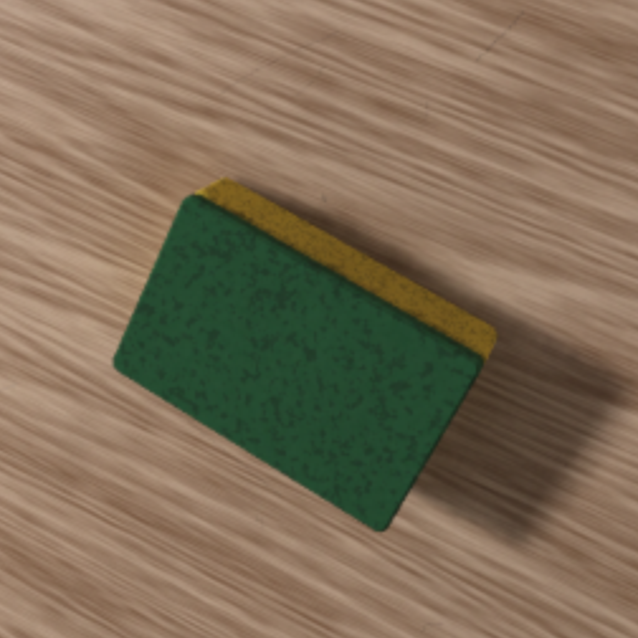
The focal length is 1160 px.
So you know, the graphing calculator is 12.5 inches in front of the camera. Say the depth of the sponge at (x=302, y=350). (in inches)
12.3
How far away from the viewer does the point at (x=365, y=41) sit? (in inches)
12.2
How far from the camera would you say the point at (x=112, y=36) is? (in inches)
13
